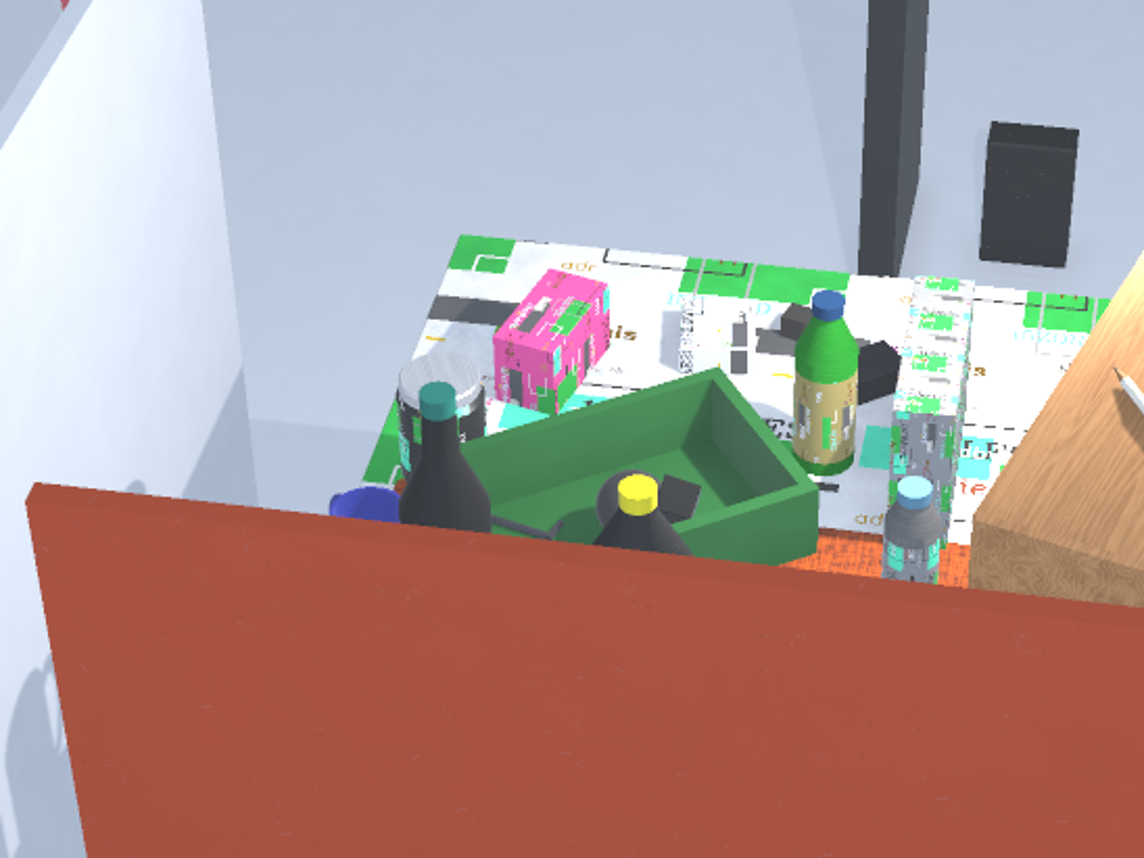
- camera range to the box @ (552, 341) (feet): 10
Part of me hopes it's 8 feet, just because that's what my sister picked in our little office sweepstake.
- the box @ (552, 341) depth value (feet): 10
